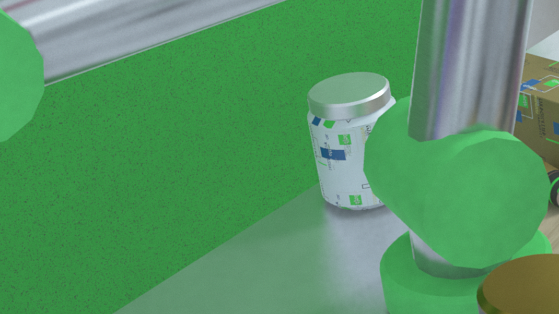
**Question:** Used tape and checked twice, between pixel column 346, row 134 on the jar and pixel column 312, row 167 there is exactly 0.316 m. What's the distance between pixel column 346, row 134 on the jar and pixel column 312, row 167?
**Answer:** I get 0.316 m.

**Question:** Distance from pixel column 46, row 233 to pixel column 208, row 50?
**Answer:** Straight line: 0.24 m.

